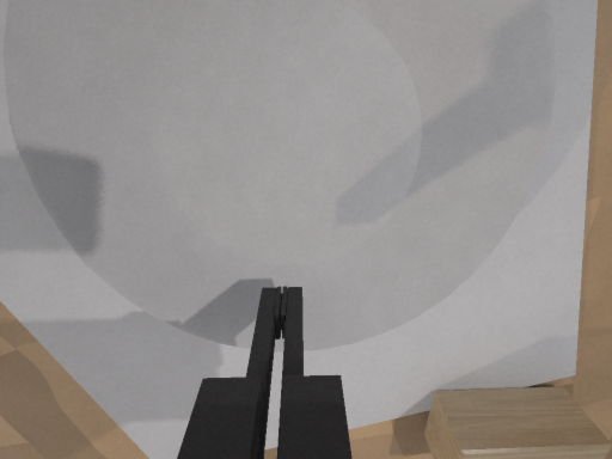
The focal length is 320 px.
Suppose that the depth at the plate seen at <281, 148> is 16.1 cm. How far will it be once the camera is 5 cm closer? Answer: 11.1 cm
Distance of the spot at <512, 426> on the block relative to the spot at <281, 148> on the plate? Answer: 24.2 cm
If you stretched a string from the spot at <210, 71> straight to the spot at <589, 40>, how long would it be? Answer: 17.4 cm
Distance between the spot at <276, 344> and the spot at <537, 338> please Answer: 18.6 cm
